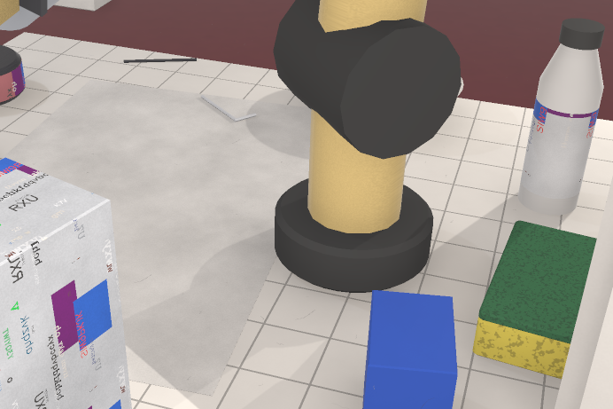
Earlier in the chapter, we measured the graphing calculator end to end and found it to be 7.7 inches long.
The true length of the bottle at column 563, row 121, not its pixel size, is 5.9 inches.
